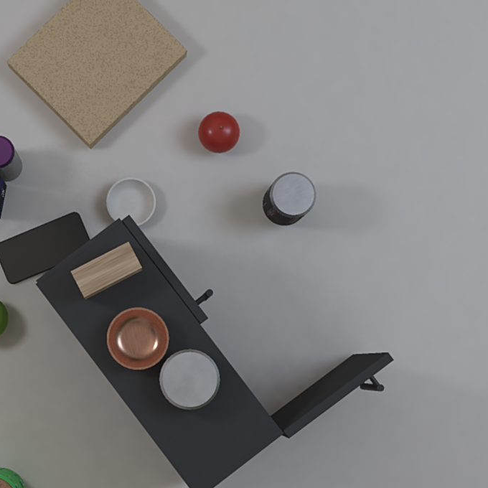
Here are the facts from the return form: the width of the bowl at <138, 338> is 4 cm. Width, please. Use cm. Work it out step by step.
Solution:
Physical size ≈ 4.0 cm (as stated)
Answer: 4.0 cm
